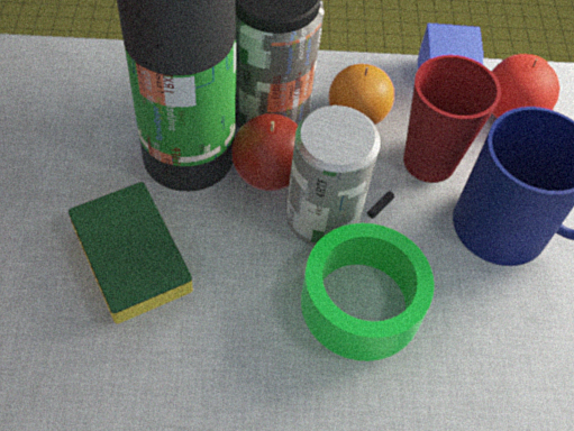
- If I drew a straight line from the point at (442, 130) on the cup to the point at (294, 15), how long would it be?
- They're about 15.7 cm apart.
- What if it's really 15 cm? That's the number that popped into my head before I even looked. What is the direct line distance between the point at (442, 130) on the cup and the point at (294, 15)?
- I'd say 15.7 cm.
